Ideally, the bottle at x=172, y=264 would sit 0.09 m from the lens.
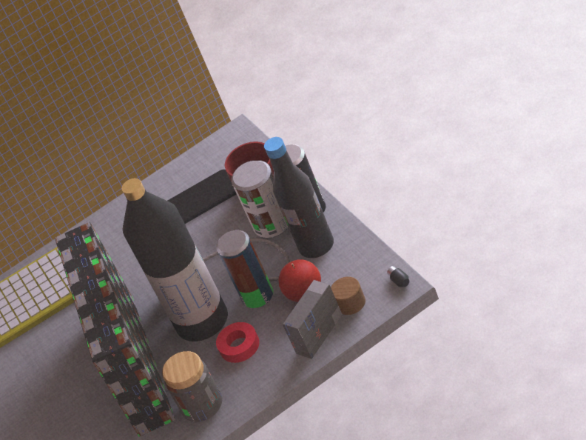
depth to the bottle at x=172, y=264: 2.35 m
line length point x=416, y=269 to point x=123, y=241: 0.88 m
